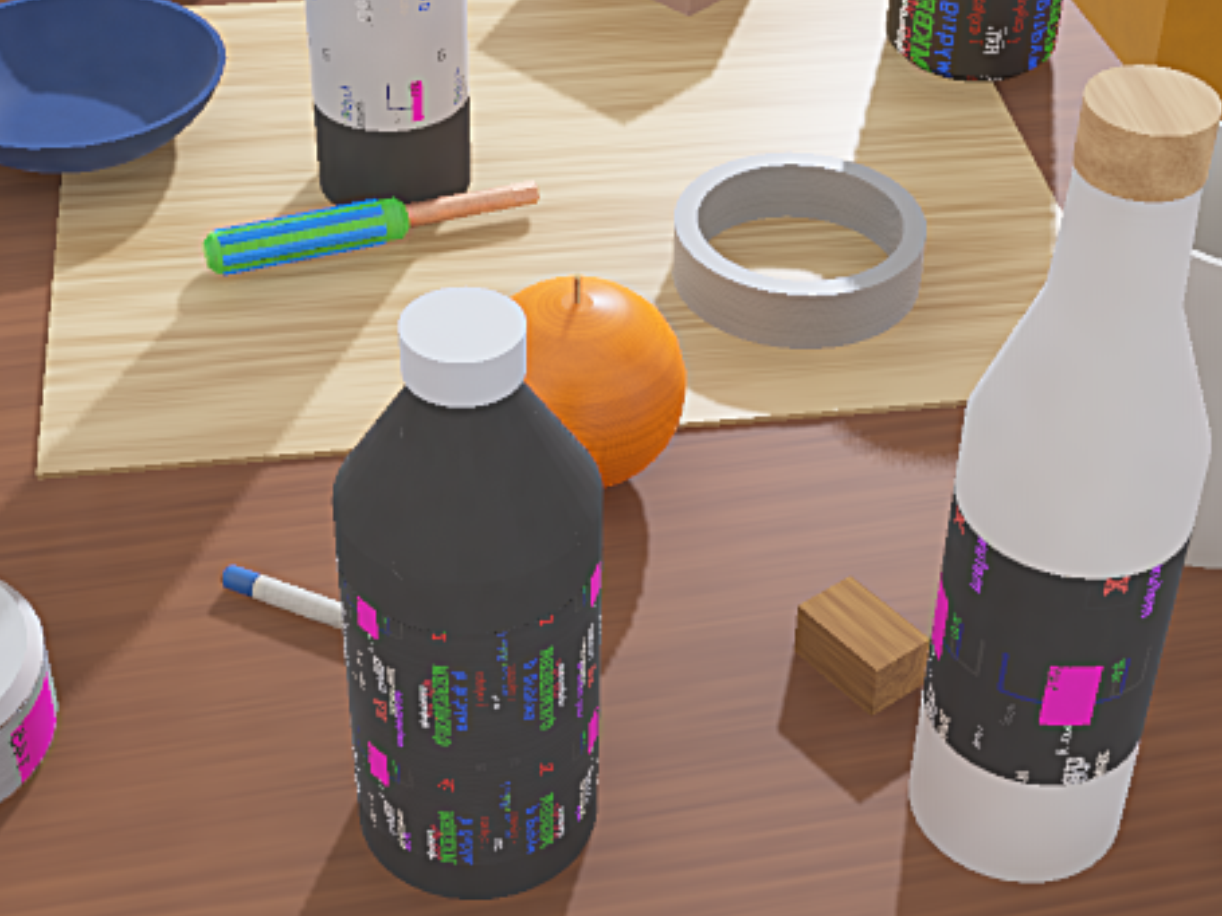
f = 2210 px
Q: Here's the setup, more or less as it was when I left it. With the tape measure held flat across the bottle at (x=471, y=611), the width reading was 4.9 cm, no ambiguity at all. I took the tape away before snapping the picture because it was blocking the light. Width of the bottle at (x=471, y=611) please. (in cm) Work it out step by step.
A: True size ≈ 4.9 cm (your figure)
No estimate is needed, so the answer is 4.9 cm.
